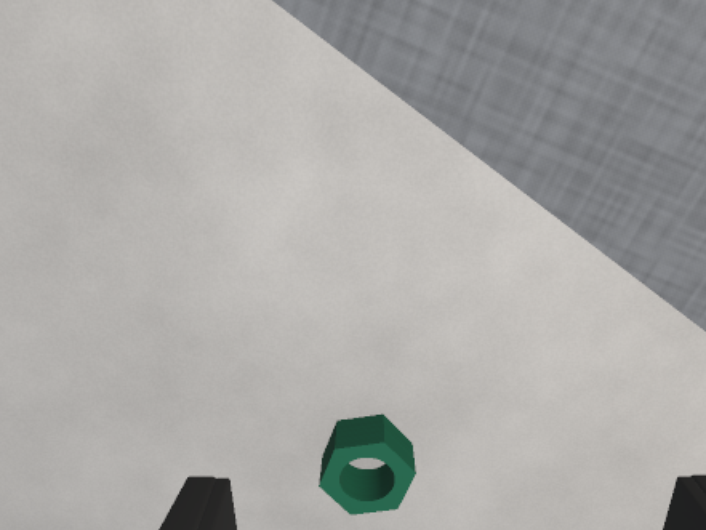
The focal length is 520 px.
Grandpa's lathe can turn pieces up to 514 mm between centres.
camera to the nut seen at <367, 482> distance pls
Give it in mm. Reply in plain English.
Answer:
Around 164 mm.
